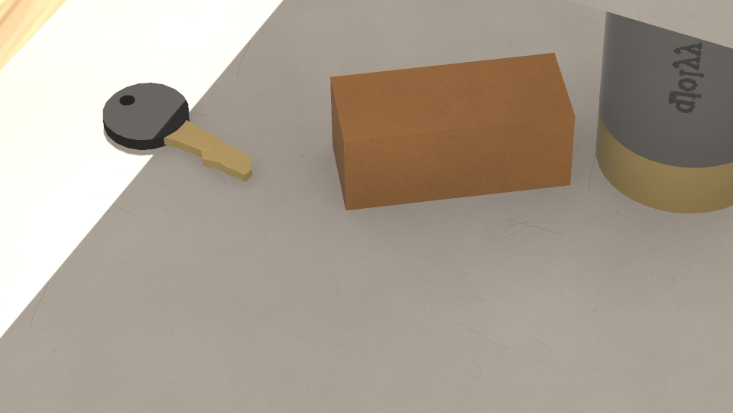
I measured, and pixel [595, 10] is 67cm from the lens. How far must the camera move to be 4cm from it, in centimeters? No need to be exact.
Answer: That comes to 63cm.
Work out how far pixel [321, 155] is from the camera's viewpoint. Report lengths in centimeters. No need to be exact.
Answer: The camera is 63cm from pixel [321, 155].
